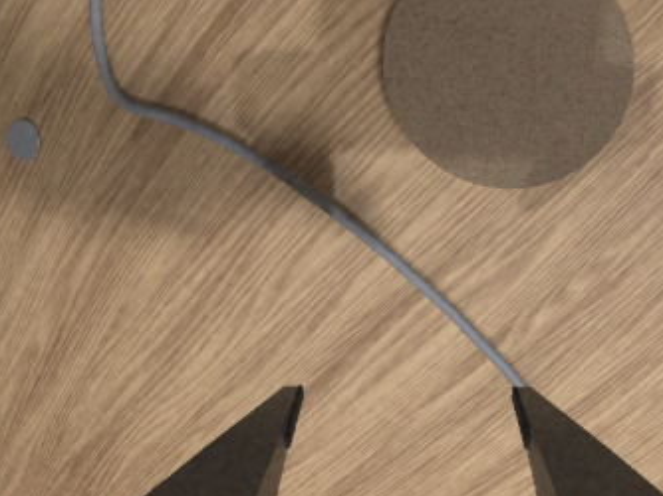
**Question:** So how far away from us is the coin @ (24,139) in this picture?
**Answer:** about 25 cm

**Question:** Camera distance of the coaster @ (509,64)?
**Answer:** about 20.7 cm

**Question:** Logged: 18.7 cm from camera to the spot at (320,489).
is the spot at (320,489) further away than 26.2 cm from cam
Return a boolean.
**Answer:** false

